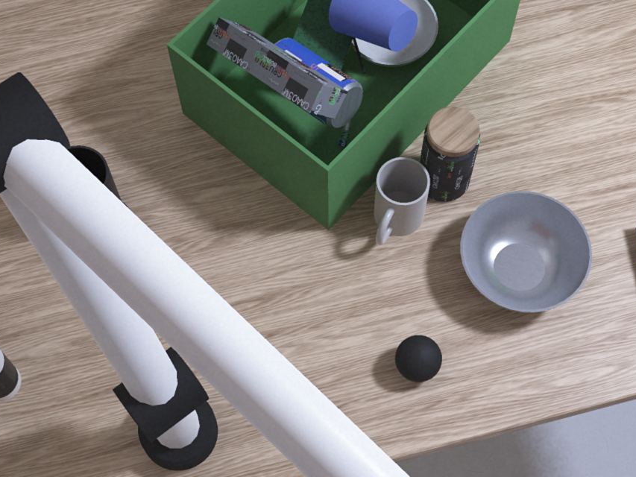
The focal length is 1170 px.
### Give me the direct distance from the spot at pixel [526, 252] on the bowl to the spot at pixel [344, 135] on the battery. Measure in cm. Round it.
28

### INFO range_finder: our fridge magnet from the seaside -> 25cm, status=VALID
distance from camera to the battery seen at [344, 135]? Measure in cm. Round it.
154

